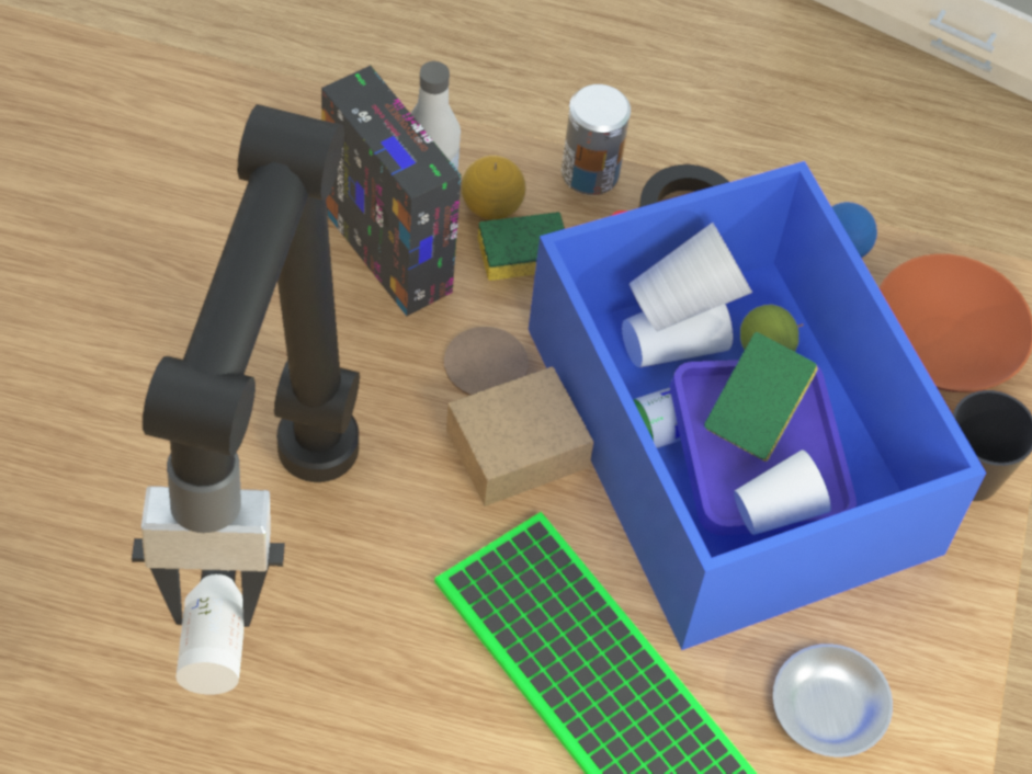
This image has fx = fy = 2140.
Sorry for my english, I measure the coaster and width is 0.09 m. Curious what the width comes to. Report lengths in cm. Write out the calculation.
True size ~ 9.0 cm (given)
No estimate is needed, so the answer is 9.0 cm.
